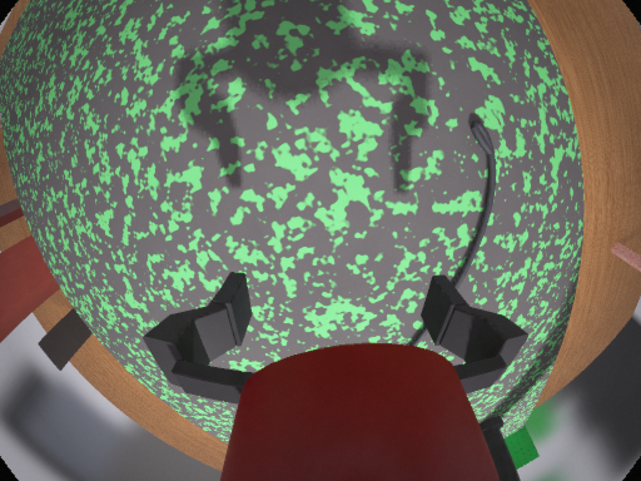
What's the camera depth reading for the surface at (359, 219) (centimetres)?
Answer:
14.1 cm.
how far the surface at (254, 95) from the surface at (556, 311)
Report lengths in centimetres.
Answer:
36.1 cm.
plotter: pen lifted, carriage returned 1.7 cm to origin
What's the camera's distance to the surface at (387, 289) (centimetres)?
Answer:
16 cm.
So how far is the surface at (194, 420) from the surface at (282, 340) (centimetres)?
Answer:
27.8 cm.
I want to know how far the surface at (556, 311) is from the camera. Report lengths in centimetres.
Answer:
17.7 cm.
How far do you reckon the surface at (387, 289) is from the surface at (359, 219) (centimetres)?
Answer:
5.5 cm.
